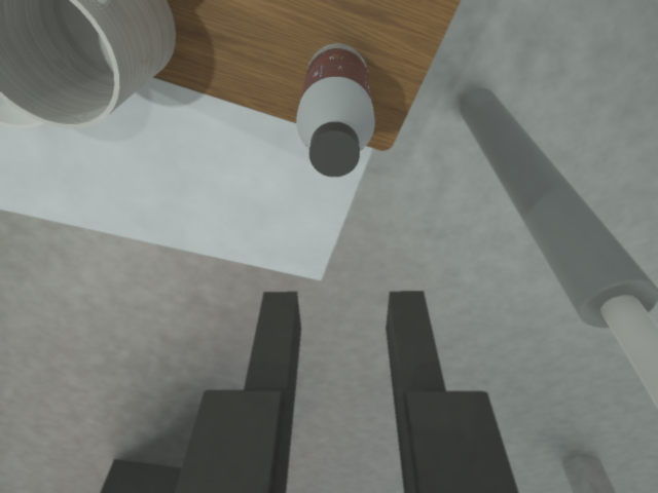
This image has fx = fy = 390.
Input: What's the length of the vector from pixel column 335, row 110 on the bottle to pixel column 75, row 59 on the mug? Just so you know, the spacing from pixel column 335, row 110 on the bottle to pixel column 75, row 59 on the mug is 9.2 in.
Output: Straight line: 9.2 in.
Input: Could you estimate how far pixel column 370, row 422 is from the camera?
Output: It's 83.5 in away.
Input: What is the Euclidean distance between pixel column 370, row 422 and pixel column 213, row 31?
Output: 84.5 in
